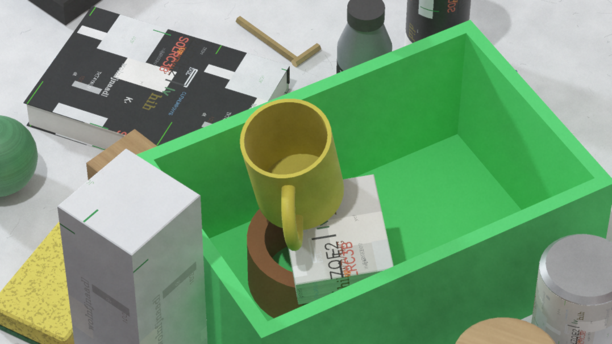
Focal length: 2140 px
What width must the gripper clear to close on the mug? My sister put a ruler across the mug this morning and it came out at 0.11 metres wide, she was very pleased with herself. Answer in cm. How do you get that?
True size = 11.0 cm, as given
So the width is 11.0 cm.
